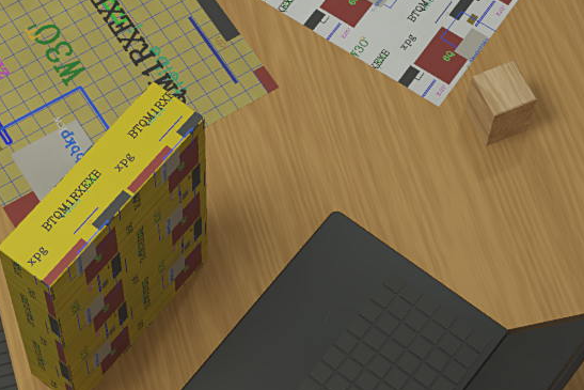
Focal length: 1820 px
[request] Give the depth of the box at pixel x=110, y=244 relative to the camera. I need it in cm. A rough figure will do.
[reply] 145 cm
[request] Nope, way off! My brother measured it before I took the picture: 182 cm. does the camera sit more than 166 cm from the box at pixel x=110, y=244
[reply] Yes
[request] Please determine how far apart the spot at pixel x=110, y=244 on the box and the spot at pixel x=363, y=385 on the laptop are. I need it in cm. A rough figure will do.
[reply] 40 cm
